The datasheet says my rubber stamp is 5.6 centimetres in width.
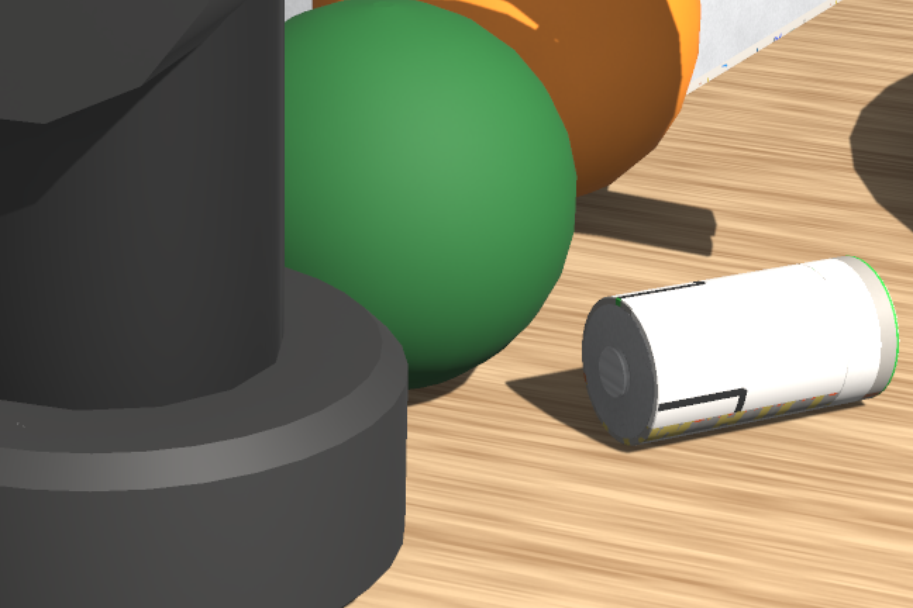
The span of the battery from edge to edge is 2.6 centimetres.
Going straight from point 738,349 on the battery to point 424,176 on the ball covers 6.2 centimetres.
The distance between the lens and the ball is 48.7 centimetres.
